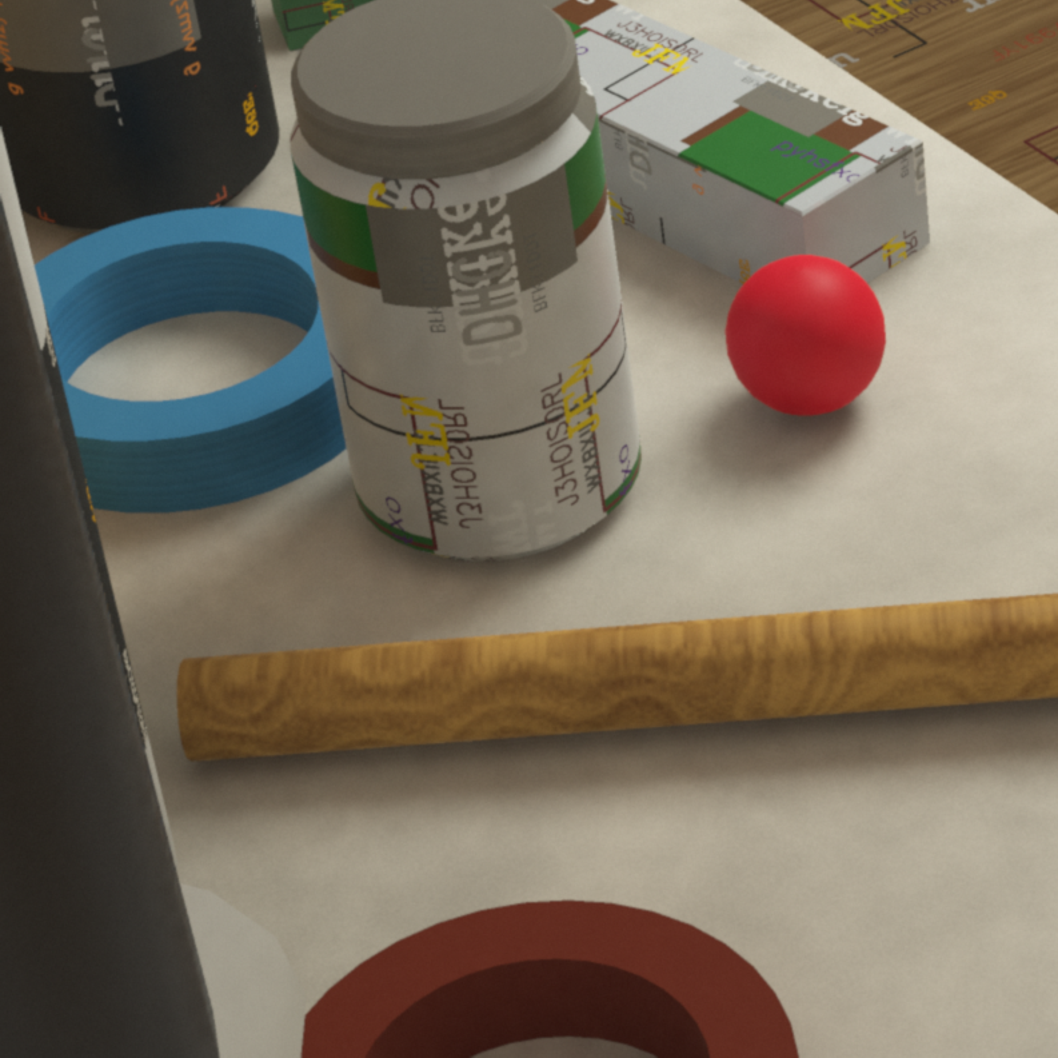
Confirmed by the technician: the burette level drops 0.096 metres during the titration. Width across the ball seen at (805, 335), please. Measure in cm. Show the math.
Distance ≈ 99.4 cm
Endpoints: (726, 335), (885, 335)
Apparent size = 885 - 726 = 159 px
Focal length ≈ 3770 px
Physical size = distance × apparent size / focal length = 99.4 × 159 / 3770 = 4.2 cm
